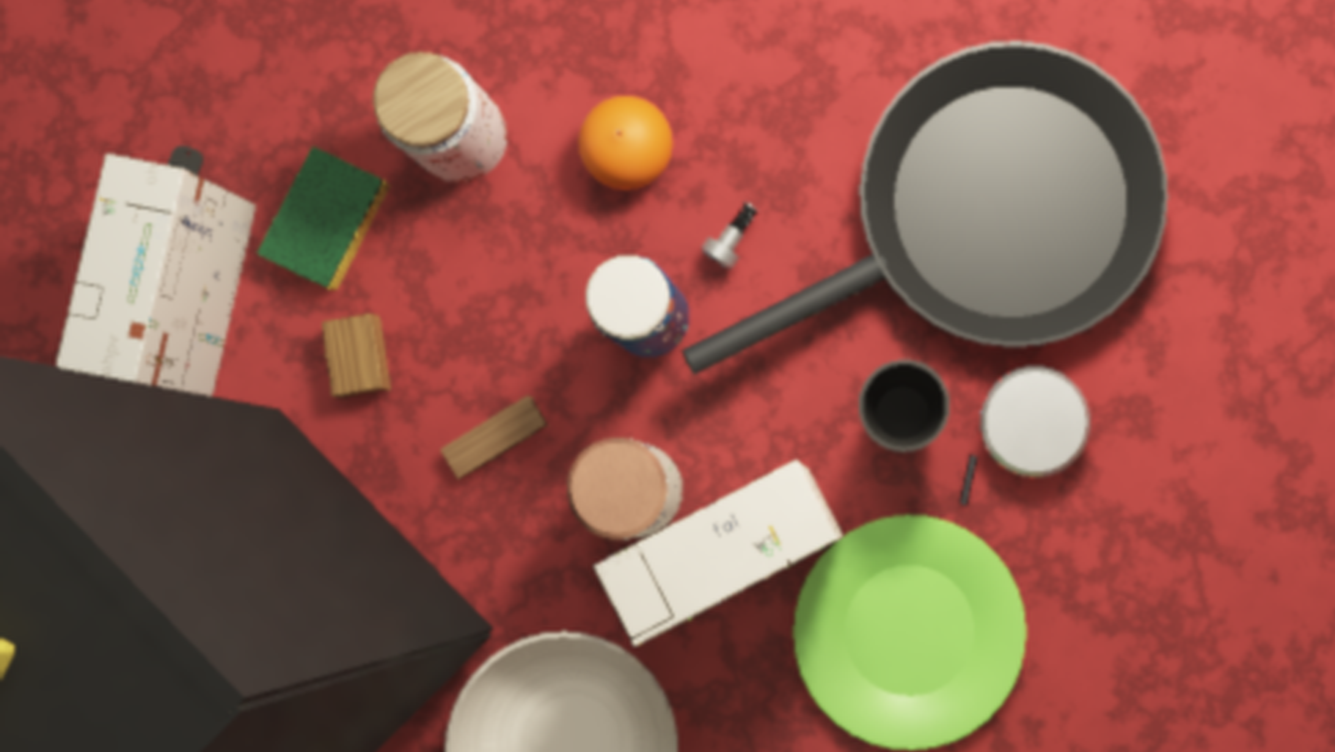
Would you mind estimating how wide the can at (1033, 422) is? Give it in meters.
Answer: About 0.08 metres.
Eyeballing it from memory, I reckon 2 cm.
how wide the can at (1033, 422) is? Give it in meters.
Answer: About 0.08 metres.
